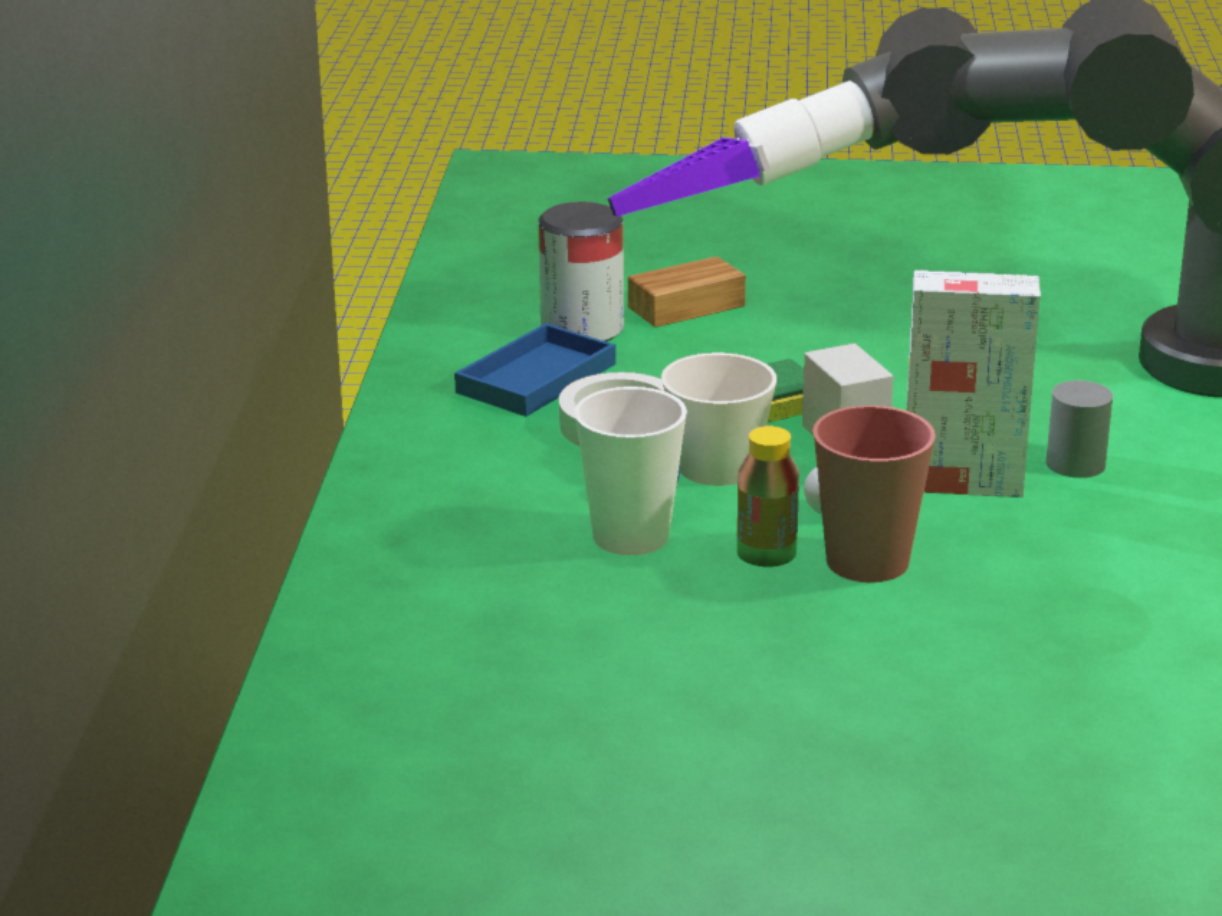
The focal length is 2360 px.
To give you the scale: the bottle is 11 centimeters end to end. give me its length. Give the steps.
Physical size = 11.0 cm (given)
No estimate is needed, so the answer is 11.0 cm.
